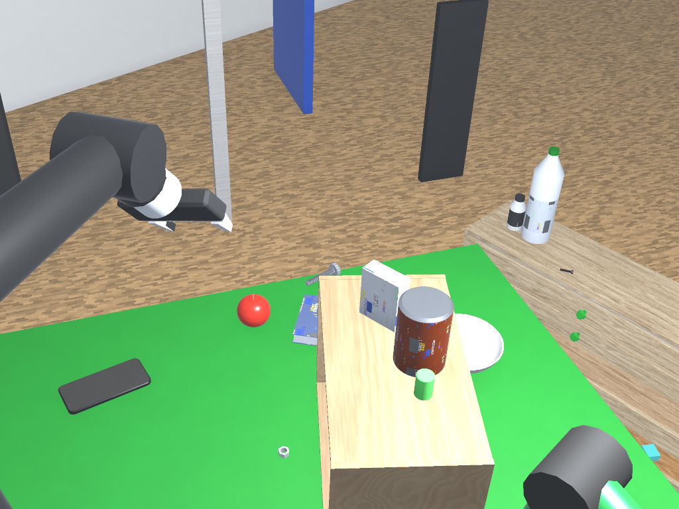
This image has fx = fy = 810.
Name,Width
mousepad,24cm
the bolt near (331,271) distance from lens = 165.9cm
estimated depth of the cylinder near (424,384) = 106.2cm
